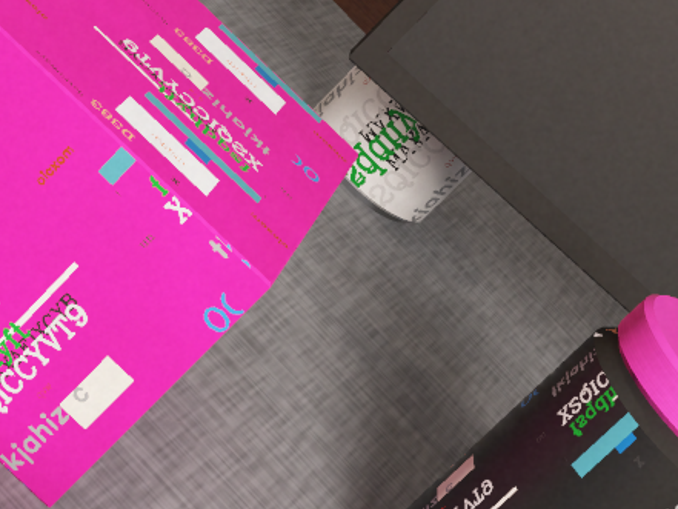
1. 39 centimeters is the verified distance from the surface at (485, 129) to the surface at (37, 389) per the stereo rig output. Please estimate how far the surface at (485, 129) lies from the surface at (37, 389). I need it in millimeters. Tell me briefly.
Straight line: 390 mm.
